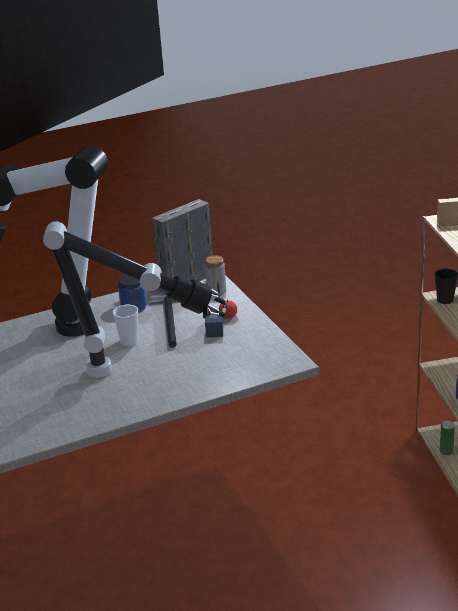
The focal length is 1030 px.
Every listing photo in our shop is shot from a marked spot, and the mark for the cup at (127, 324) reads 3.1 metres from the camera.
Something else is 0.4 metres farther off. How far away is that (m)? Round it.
3.5 metres
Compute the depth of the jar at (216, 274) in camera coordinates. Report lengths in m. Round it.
3.3 metres
